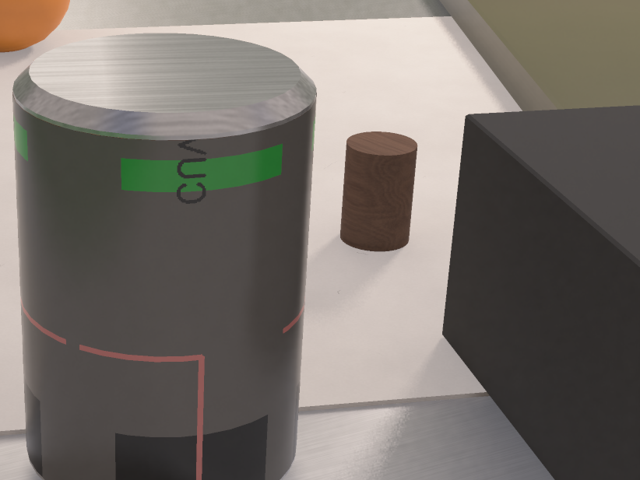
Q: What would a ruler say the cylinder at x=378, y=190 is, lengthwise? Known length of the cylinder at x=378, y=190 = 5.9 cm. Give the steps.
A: Physical span: about 5.9 cm (from the question)
So the length is 5.9 cm.
